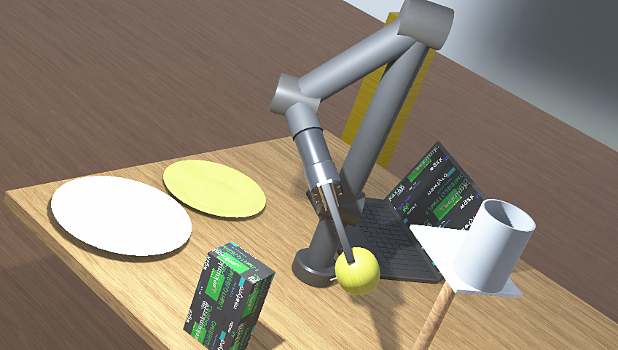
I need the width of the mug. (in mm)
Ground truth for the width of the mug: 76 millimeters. 76 millimeters
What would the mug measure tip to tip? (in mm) 128 millimeters
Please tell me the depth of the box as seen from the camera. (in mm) 1249 millimeters
